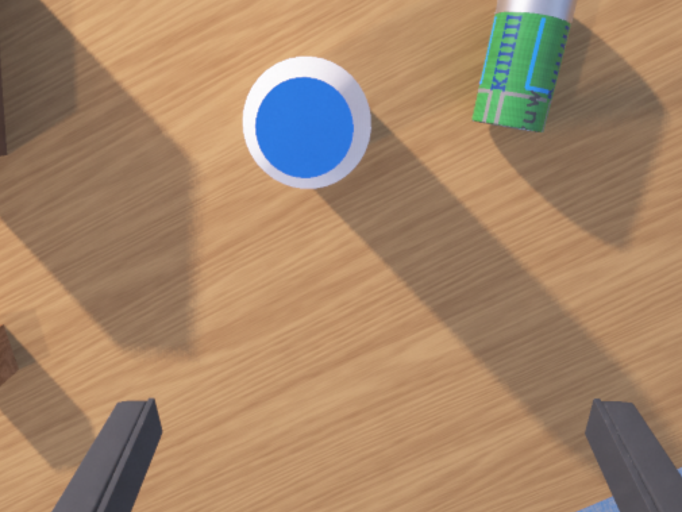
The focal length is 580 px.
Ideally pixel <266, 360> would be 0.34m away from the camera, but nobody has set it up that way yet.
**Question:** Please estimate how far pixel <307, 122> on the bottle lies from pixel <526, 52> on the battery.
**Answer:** That's roughly 0.122m.

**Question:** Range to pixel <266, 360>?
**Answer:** It's about 0.315m away.

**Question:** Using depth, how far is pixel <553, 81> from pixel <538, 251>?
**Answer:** My estimate is 0.089m.

